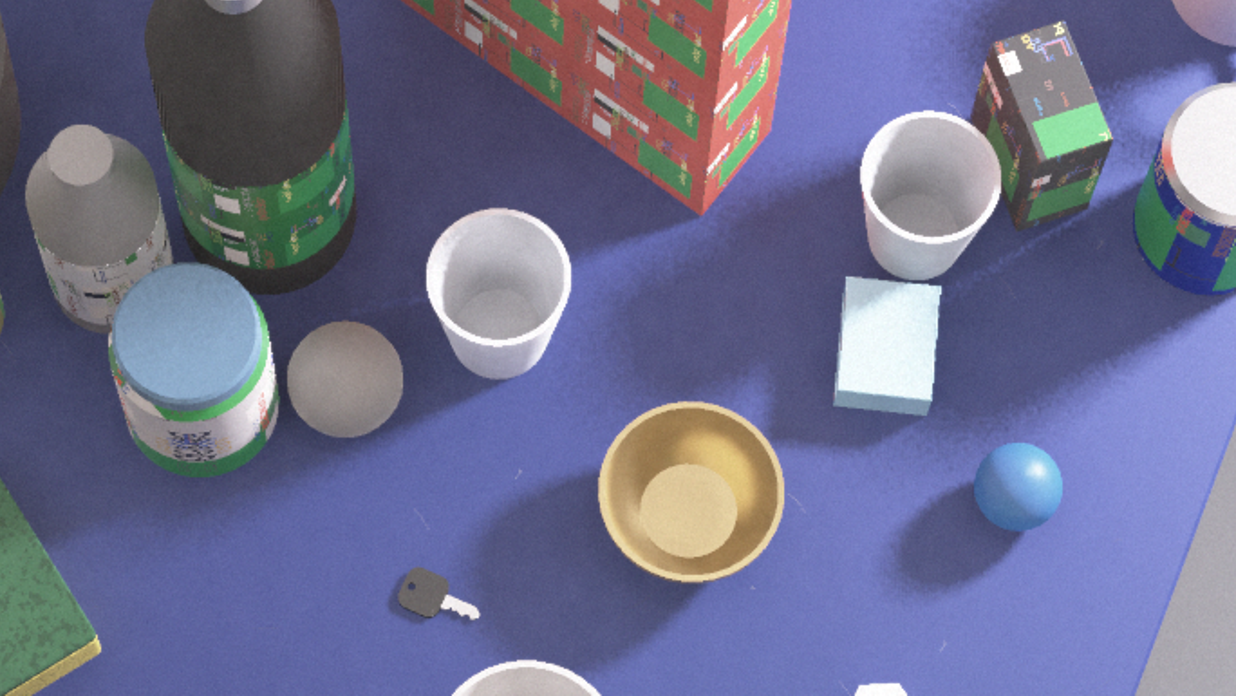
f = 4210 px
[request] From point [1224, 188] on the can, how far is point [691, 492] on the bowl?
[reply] Looks like 0.3 meters.
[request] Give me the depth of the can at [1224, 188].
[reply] 2.01 meters or so.
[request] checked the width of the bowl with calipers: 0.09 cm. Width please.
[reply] I think there's been a mix-up: it looks like 0.09 meters, not 0.09 cm.
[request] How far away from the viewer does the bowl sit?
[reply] I'd say 2.06 meters.
